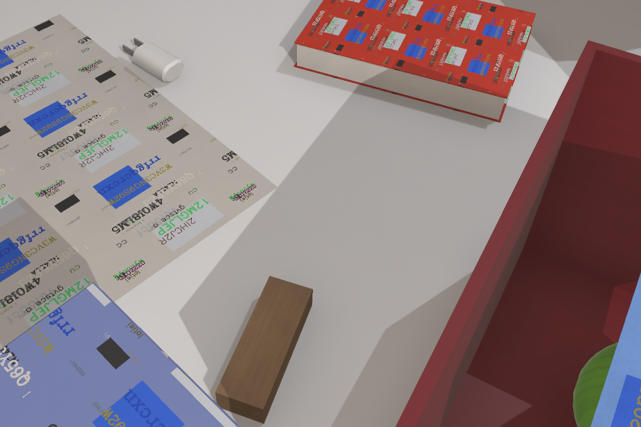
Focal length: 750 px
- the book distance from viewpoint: 62.3 cm.
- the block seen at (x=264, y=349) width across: 3.1 cm.
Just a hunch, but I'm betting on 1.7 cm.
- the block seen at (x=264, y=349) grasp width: 3.1 cm.
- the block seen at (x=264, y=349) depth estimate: 43.6 cm.
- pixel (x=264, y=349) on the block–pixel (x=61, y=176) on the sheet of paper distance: 21.7 cm.
